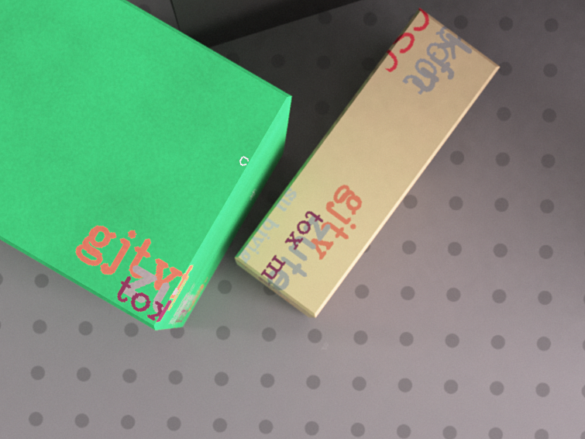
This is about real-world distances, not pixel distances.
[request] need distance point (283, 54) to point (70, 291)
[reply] Approx. 0.102m
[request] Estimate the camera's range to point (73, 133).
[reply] Approx. 0.463m
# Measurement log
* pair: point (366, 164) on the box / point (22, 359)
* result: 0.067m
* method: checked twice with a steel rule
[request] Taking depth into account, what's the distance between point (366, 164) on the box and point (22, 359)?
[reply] 0.067m
